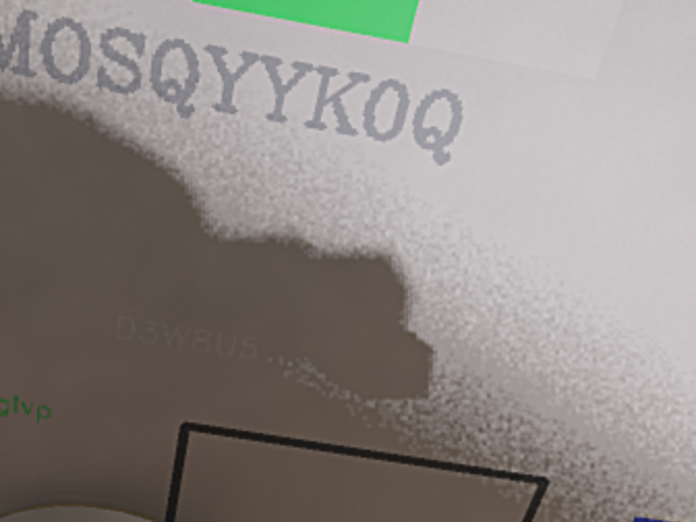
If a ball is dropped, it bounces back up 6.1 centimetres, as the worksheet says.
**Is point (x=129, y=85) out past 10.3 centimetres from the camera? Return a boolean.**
True

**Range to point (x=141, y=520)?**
Approx. 15.1 centimetres.

